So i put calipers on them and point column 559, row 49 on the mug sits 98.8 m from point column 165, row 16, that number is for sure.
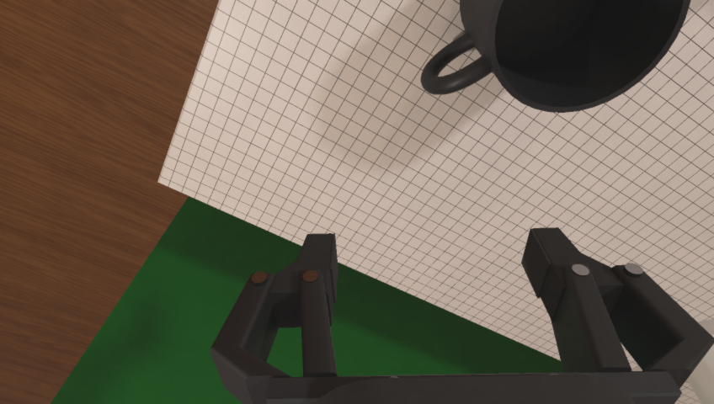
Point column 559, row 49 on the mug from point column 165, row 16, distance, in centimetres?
Roughly 98.8 centimeters. The 98.8 m figure must have the wrong number or unit.

